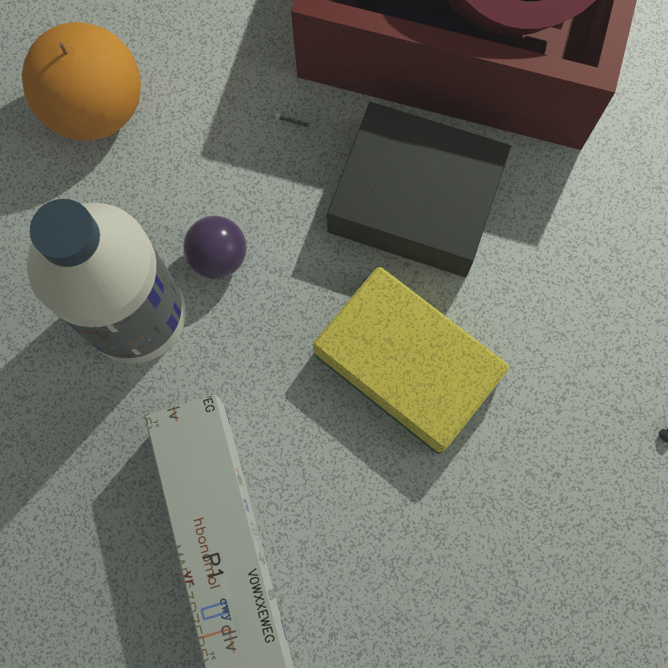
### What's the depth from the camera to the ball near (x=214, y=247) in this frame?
The ball near (x=214, y=247) sits 53 centimetres from the camera.

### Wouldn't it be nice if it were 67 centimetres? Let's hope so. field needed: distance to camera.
The range from the camera to the ball near (x=214, y=247) is 53 centimetres.

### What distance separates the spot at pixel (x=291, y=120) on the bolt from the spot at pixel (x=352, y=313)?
Going straight from the spot at pixel (x=291, y=120) on the bolt to the spot at pixel (x=352, y=313) covers 15 centimetres.

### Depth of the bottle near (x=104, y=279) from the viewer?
Along the camera's viewing axis, the bottle near (x=104, y=279) is 43 centimetres out.

